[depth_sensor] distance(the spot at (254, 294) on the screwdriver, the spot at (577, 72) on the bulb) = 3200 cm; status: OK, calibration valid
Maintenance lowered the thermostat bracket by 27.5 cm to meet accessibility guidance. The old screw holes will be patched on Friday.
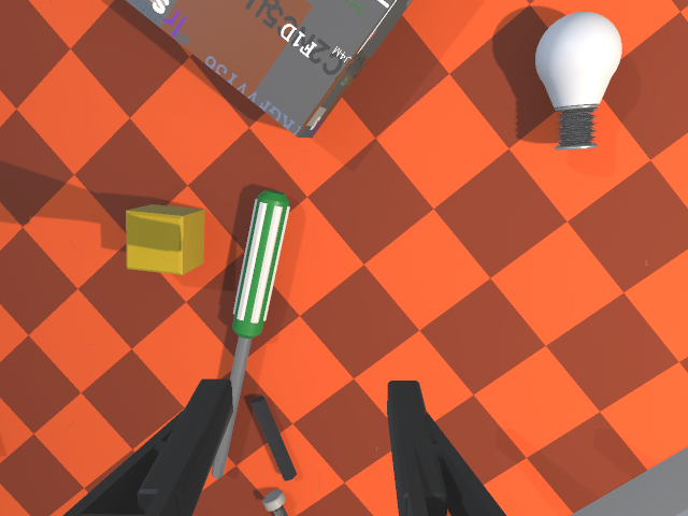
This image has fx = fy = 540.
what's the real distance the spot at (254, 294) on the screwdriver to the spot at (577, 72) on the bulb I think there's been a mix-up: it looks like 16.5 cm, not 3200 cm.
